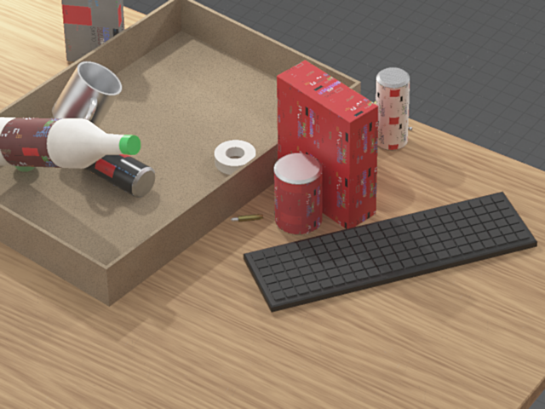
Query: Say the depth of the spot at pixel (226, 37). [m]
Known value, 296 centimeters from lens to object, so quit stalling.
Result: 2.96
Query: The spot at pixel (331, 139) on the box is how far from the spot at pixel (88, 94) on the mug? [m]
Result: 0.32
